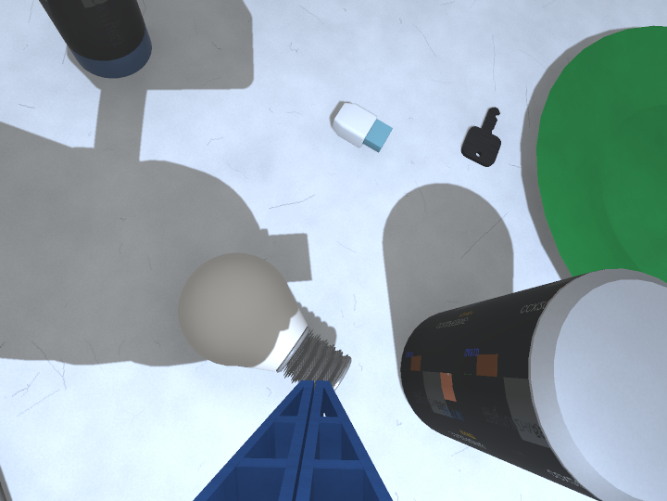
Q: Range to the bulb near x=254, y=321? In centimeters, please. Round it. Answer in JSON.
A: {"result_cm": 17}
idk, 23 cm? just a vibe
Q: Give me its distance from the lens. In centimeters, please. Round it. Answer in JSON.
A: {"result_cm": 17}
